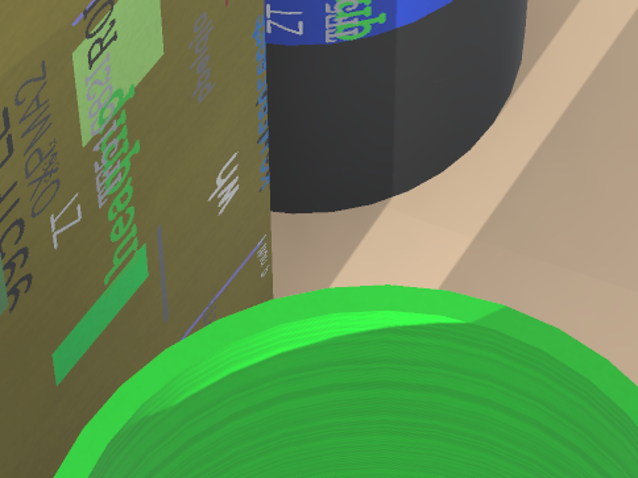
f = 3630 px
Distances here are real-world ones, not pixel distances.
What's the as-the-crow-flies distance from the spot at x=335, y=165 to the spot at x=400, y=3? approx 3.5 cm
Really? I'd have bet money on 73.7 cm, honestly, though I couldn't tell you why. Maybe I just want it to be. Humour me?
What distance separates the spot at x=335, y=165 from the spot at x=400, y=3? Close to 3.5 cm.
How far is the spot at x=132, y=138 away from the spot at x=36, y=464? They're about 4.7 cm apart.
